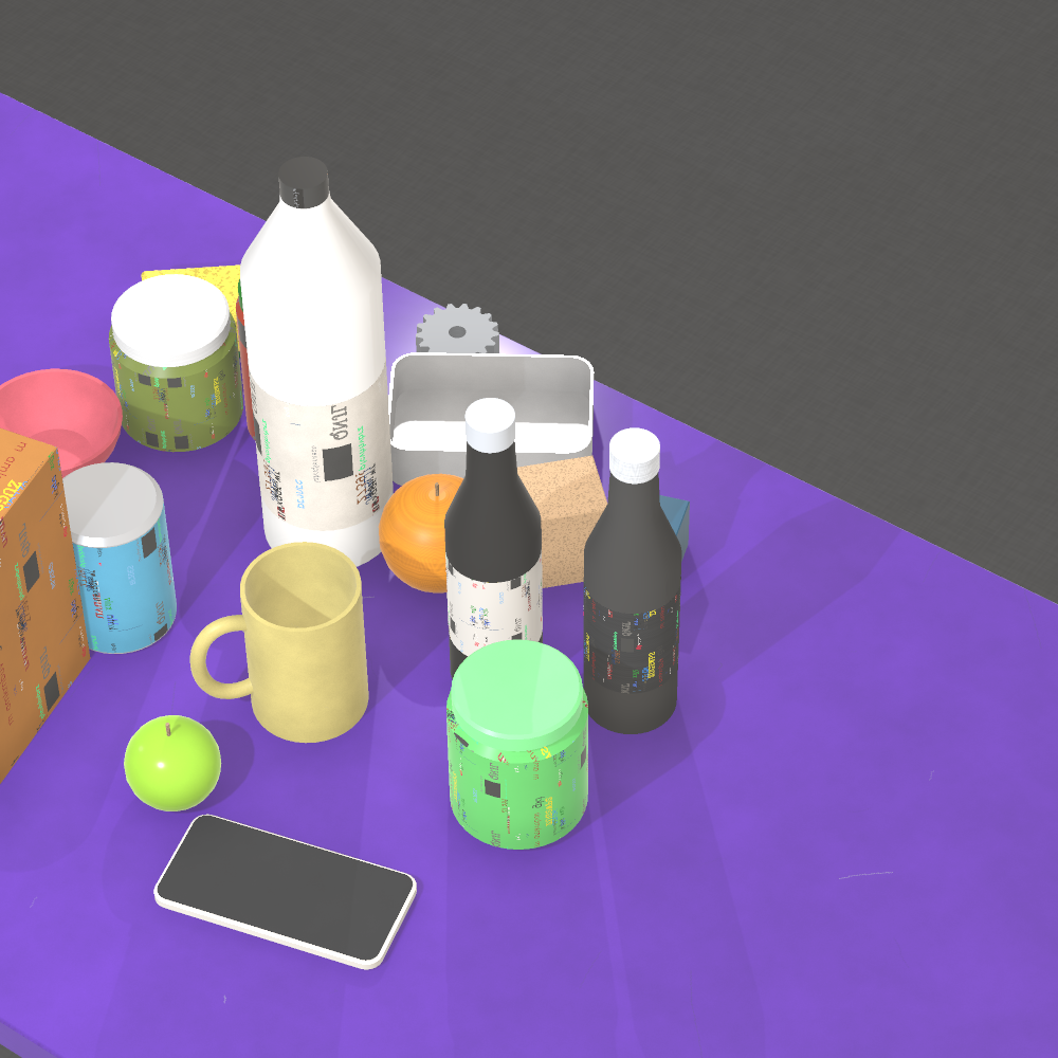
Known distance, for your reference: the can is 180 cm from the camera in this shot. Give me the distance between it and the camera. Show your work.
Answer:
Depth ~ 180.0 cm (as stated)
No estimate is needed, so the answer is 180.0 cm.
